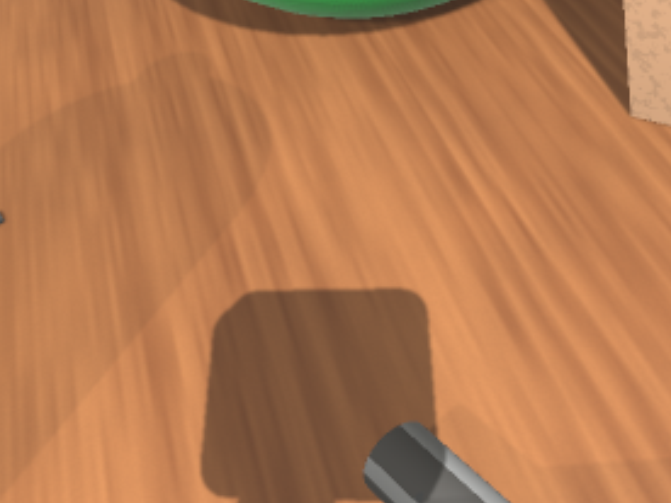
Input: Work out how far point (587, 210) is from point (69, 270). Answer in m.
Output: That's roughly 0.125 m.
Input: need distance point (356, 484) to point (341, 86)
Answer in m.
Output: 0.126 m or so.
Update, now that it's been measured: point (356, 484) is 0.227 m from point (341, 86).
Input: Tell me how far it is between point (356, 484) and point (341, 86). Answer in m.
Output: I get 0.227 m.
